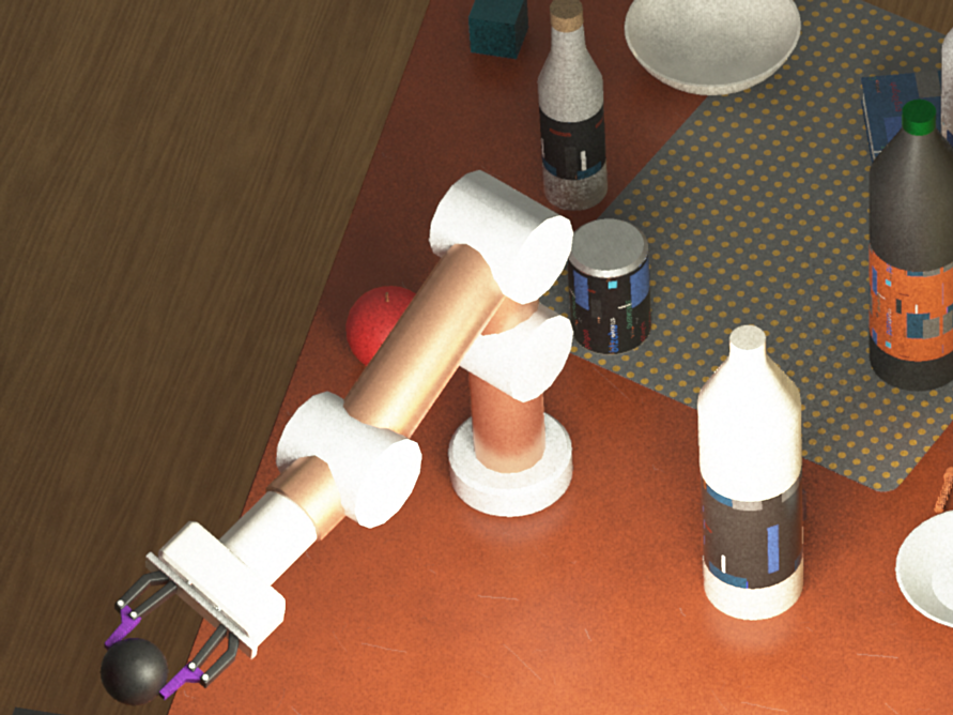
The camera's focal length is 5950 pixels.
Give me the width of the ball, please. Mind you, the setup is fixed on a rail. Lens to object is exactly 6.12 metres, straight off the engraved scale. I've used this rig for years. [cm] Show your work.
Distance = 612.0 cm (given)
Endpoints: (101, 671), (167, 671)
Apparent size = 167 - 101 = 66 px
Real size = distance * apparent size / focal length = 612.0 * 66 / 5950 = 6.8 cm
